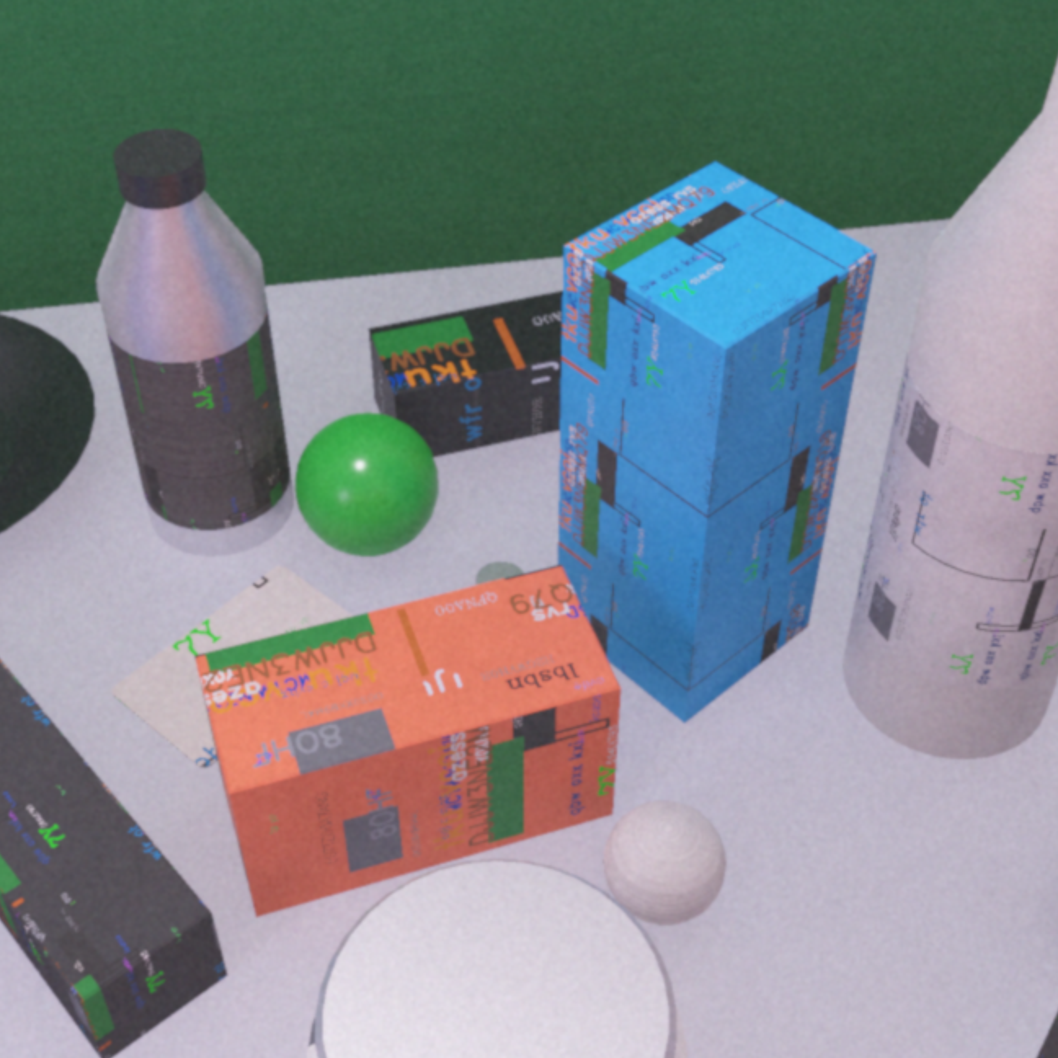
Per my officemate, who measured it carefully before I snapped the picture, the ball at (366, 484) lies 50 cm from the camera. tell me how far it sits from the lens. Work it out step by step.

Depth ≈ 50.0 cm (from the question)
There's nothing to calculate: the depth is 50.0 cm.
